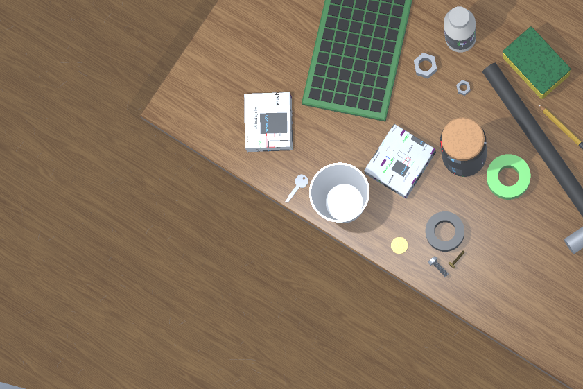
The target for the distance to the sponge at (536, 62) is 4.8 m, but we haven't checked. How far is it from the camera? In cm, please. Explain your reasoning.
Actual size ~ 9.5 cm
Edges: (515, 40), (557, 85)
Apparent size = sqrt((557 - 515)**2 + (85 - 40)**2) = 62 px
Focal length ~ 1720 px
Depth = focal length * actual size / apparent size = 1720 * 9.5 / 62 = 263.5 cm
